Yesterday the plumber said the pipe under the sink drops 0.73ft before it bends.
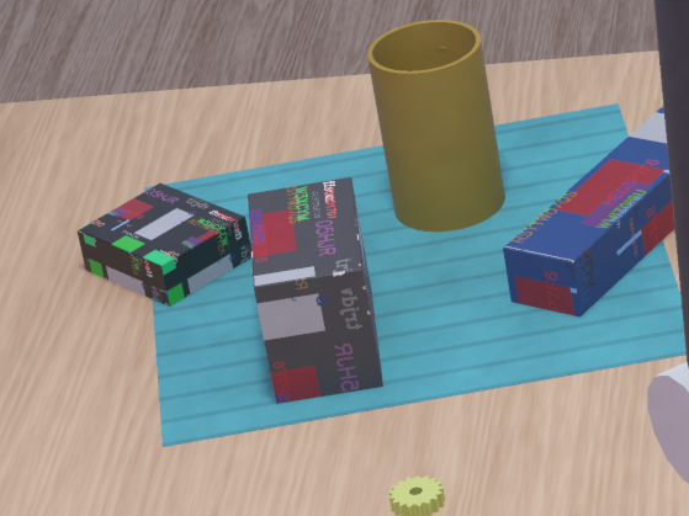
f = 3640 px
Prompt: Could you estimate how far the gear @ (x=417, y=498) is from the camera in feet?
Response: 7ft.

